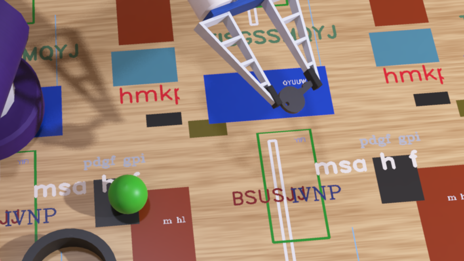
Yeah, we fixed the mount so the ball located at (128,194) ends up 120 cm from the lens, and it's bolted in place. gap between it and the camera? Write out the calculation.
Depth: about 120.0 cm (your figure)
There's nothing to calculate: the depth is 120.0 cm.
